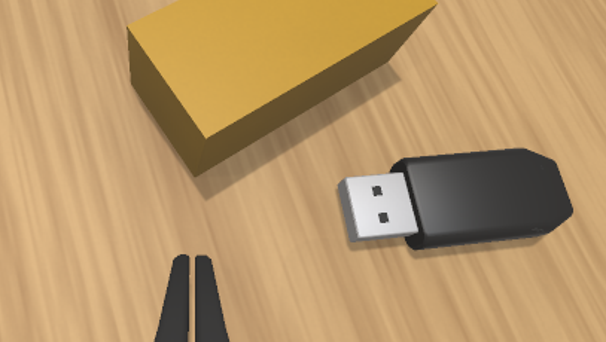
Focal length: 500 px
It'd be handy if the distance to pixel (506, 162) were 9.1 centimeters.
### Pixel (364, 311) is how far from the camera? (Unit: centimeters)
It's about 9.9 cm away.

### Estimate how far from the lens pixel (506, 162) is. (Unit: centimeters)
Somewhere near 10.9 cm.

